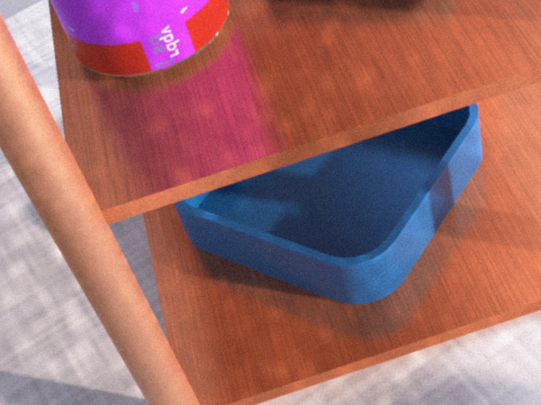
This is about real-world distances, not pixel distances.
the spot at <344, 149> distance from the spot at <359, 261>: 12 centimetres
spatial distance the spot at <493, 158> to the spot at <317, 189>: 10 centimetres
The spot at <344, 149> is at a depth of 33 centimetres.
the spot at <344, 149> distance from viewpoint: 33 centimetres
